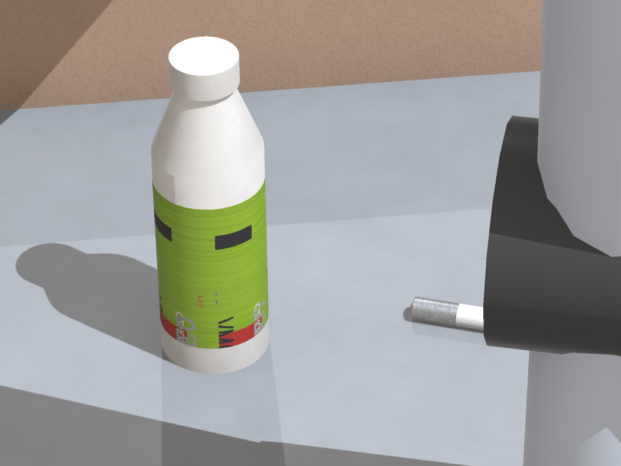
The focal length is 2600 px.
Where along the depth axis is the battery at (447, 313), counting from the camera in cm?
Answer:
Around 119.9 cm.
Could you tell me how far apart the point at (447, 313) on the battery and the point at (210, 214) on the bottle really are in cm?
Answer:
Around 13.8 cm.
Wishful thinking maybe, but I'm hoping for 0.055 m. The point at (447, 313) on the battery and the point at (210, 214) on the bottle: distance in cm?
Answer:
Around 13.8 cm.
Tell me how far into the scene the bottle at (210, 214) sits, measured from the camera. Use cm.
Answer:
Around 112.5 cm.
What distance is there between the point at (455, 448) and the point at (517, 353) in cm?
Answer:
Around 7.1 cm.
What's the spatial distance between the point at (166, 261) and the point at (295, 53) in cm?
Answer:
Around 22.9 cm.
